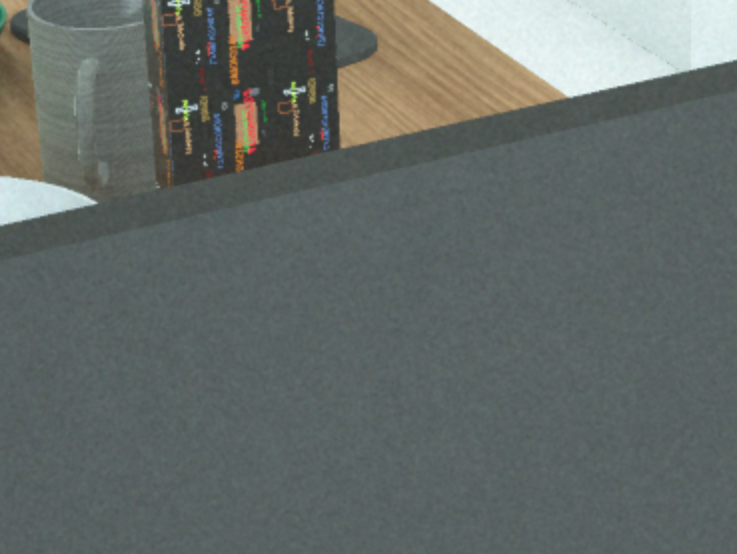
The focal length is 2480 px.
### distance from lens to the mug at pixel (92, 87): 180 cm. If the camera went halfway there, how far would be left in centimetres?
90

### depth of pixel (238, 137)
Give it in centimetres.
165.7

